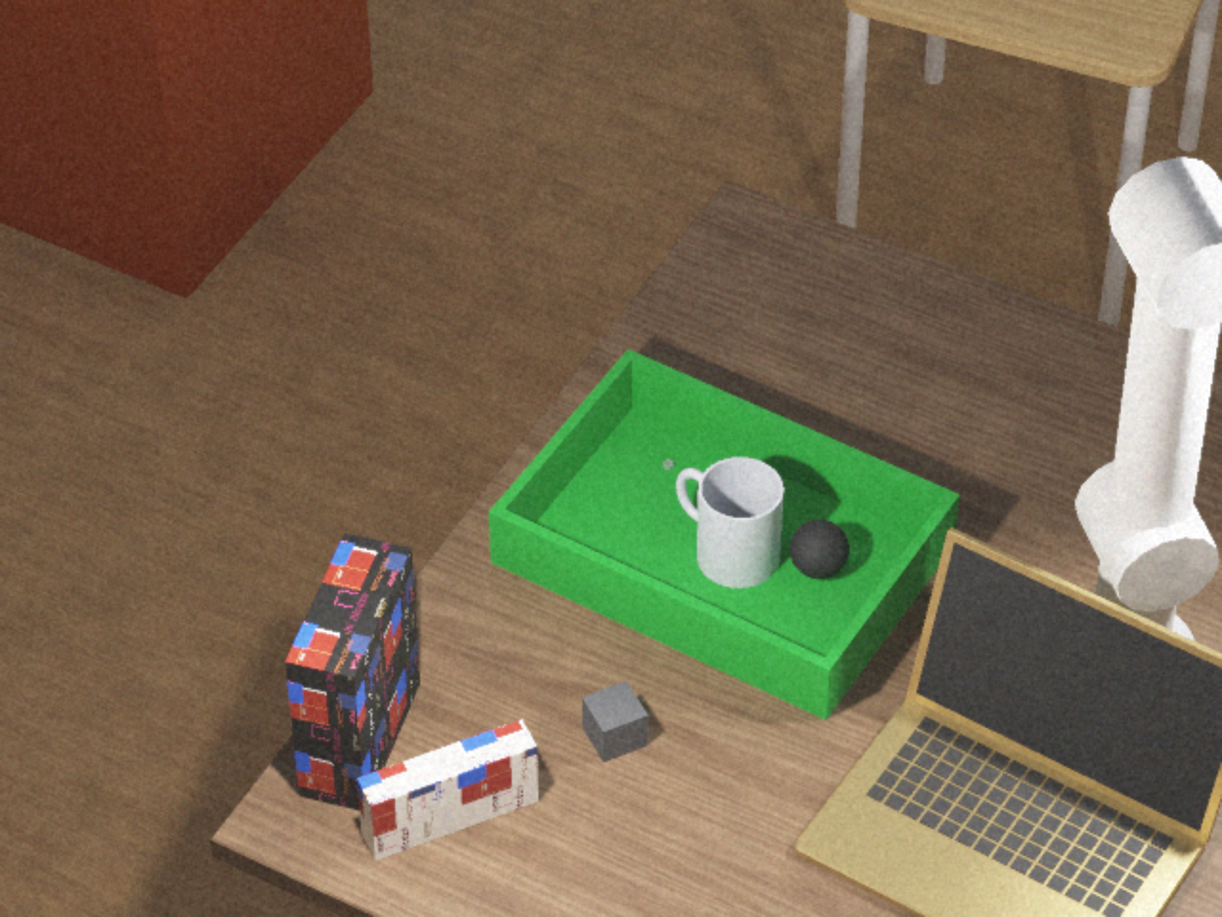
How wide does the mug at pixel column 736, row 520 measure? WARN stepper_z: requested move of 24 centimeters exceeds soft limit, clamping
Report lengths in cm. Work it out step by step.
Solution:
Depth ~ 354.7 cm
Edge pixels: (698, 532), (781, 512)
Size in the image = sqrt((781 - 698)**2 + (532 - 512)**2) = 85 px
Focal length ~ 3660 px
Actual size = depth * size in the image / focal length = 354.7 * 85 / 3660 = 8.2 cm
